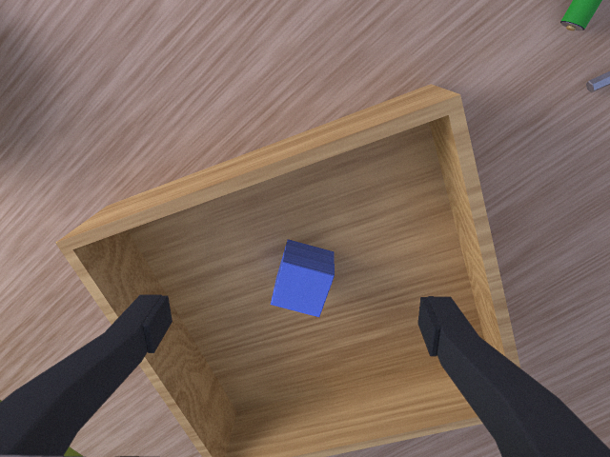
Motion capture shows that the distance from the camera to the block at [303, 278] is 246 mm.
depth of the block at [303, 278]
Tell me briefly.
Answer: 246 mm, going by the figure you gave.
